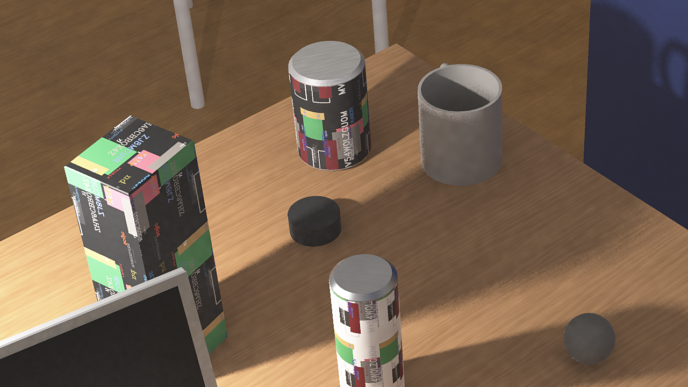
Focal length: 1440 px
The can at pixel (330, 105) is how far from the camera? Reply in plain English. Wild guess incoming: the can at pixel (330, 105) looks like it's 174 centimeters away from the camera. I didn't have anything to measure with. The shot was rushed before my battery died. The z-distance from the camera to the can at pixel (330, 105) is 137 centimeters.
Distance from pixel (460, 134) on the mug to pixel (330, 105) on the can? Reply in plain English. The direct distance between pixel (330, 105) on the can and pixel (460, 134) on the mug works out to 13 centimeters.
